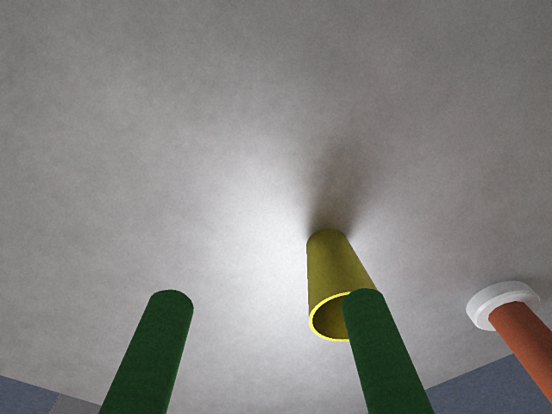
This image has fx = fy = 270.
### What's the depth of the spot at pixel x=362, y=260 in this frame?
Somewhere near 35.1 centimetres.

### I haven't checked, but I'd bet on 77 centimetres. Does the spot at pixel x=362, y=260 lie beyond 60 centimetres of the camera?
No.

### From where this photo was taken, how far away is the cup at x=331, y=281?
It's roughly 24.5 centimetres from the lens.

